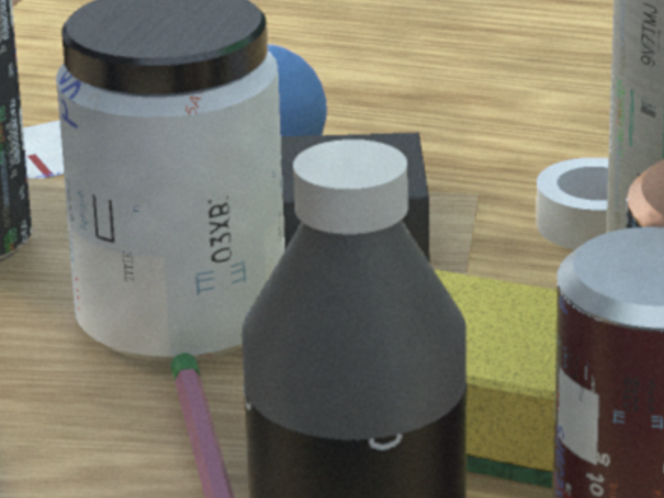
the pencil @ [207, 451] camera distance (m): 0.743
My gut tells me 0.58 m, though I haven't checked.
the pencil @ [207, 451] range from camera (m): 0.743
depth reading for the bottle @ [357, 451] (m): 0.586
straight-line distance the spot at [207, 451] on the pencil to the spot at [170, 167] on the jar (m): 0.101
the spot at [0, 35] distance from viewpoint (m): 0.845
